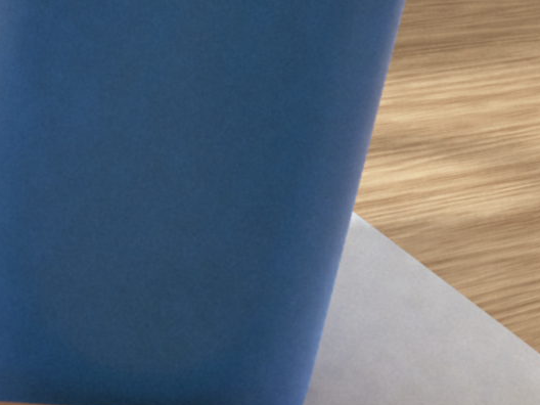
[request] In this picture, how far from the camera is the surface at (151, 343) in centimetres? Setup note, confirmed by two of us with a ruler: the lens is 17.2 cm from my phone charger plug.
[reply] ~26.3 cm
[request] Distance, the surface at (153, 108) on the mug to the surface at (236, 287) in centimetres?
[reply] ~3.5 cm
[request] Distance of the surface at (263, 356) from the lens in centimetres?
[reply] ~27.4 cm
